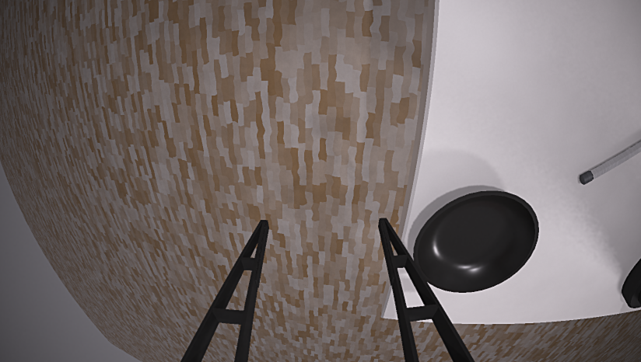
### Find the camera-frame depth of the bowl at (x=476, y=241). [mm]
It's about 178 mm away.

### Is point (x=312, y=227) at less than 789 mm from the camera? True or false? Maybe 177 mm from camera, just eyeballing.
false

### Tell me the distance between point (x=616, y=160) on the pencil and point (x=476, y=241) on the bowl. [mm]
~124 mm

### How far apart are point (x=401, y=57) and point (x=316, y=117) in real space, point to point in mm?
roughly 334 mm

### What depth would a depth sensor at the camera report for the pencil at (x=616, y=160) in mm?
120 mm from the camera.

